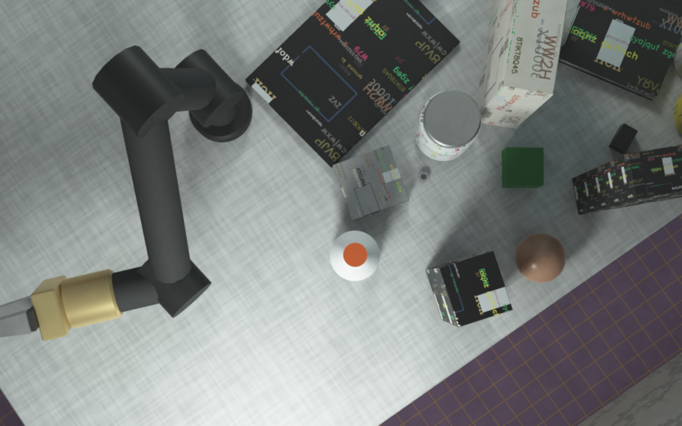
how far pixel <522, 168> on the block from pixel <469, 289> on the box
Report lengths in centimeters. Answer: 25.2 centimetres
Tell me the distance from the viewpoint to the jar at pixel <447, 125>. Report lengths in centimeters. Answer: 126.4 centimetres
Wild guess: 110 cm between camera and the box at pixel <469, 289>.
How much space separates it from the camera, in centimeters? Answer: 116.8 centimetres
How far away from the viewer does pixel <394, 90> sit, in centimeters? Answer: 138.7 centimetres
